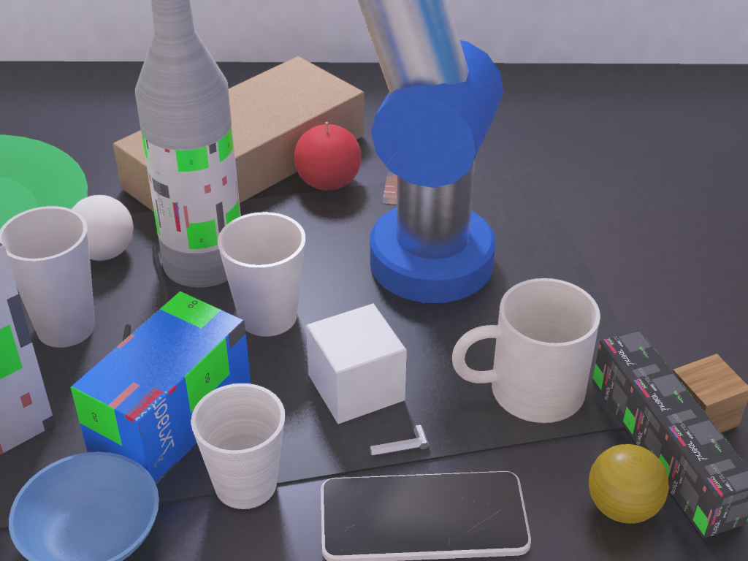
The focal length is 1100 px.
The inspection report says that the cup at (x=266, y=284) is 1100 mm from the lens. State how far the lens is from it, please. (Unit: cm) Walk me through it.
Distance: about 110.0 cm, as given
So the depth is 110.0 cm.
